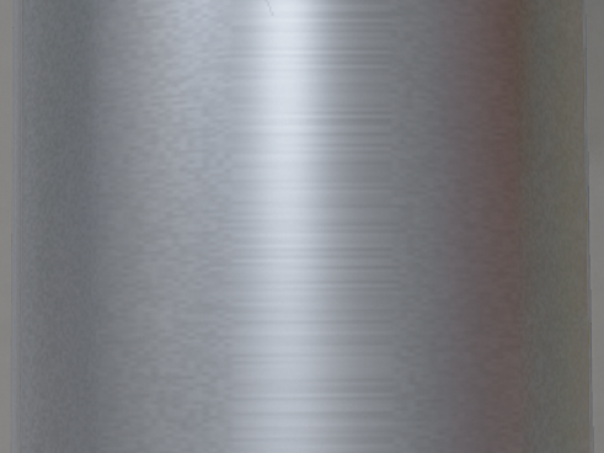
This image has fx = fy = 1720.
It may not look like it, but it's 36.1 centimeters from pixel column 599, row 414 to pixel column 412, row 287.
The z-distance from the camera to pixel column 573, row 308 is 18 centimeters.
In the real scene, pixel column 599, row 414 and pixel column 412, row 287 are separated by 36.1 centimeters, point to point.
